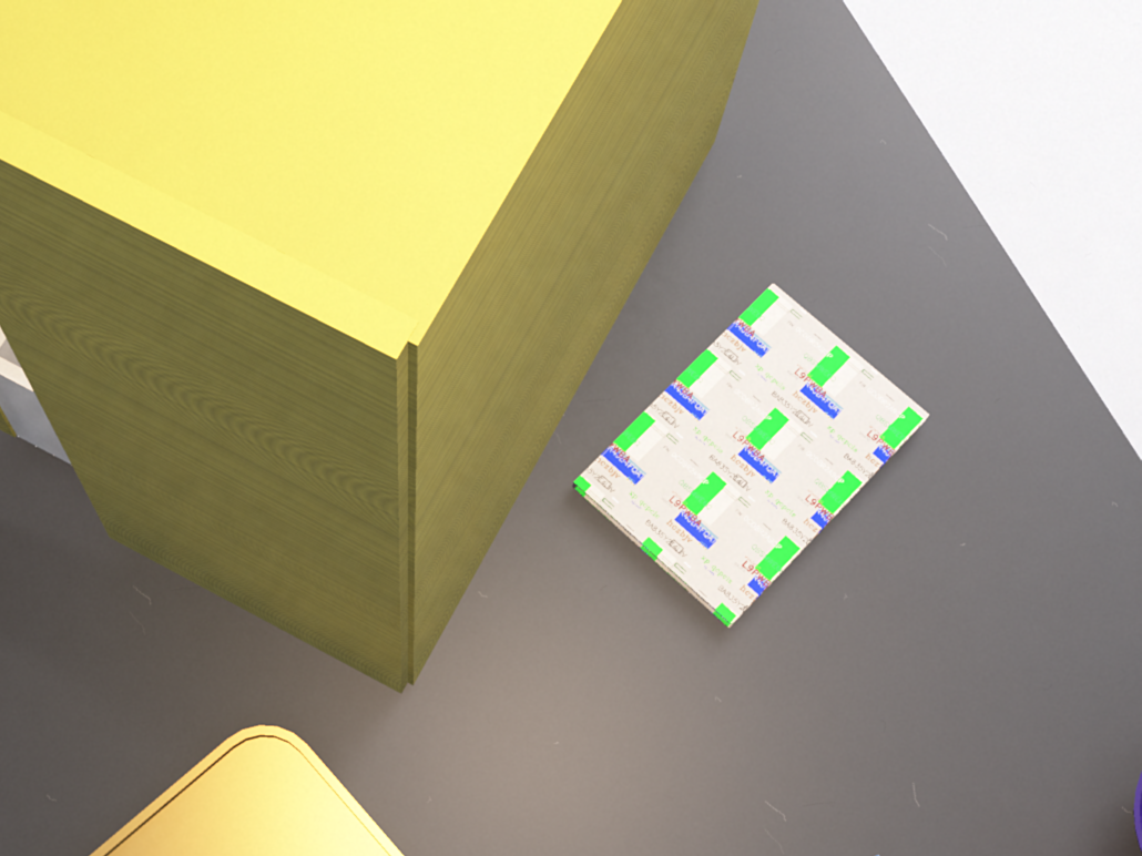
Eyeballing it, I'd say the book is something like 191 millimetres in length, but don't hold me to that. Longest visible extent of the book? about 178 millimetres
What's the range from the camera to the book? about 1066 millimetres
